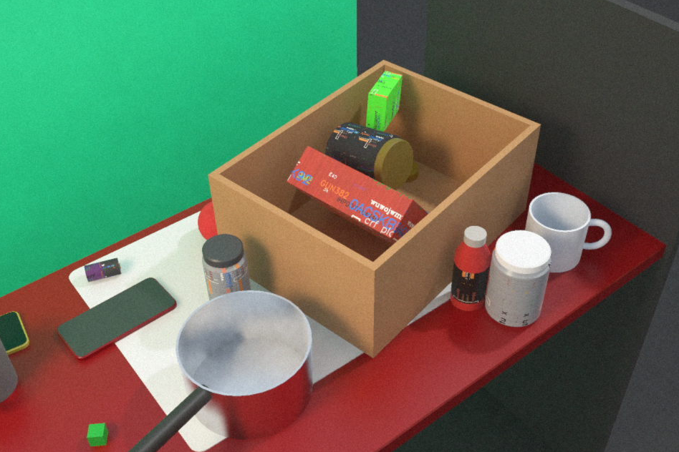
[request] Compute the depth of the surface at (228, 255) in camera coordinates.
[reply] Depth: 108.1 cm.
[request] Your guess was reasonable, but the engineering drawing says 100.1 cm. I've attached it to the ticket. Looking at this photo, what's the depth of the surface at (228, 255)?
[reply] It's 100.1 cm away.
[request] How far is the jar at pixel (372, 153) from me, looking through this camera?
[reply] That's 112.4 cm.
